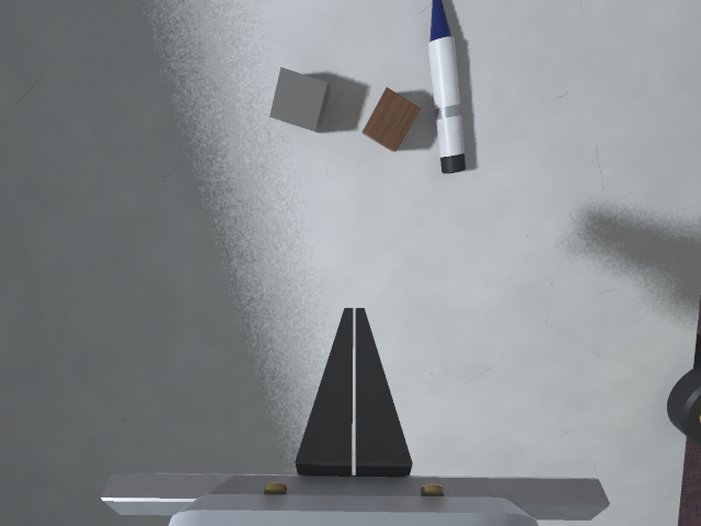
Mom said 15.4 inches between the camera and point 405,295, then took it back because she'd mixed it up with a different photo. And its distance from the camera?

13 inches

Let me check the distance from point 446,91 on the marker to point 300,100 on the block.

4.1 inches

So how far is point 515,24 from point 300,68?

6.3 inches

